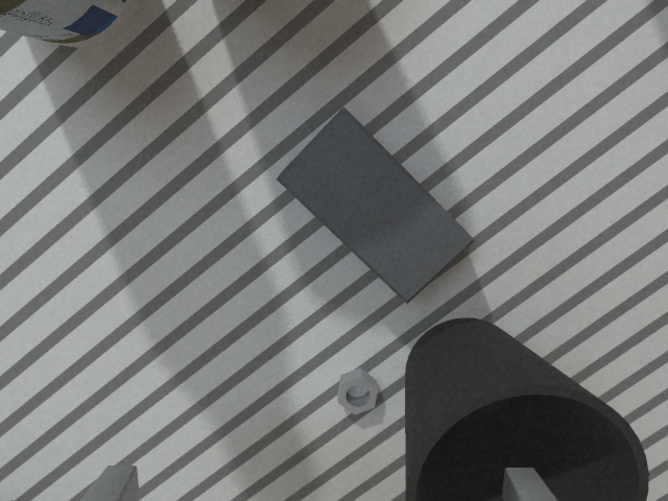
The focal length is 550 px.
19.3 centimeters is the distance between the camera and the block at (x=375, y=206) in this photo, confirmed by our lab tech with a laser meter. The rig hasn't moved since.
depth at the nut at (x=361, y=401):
24 centimeters
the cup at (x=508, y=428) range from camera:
23.1 centimeters
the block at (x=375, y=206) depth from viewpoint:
19.3 centimeters
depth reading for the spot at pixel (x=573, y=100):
21.4 centimeters
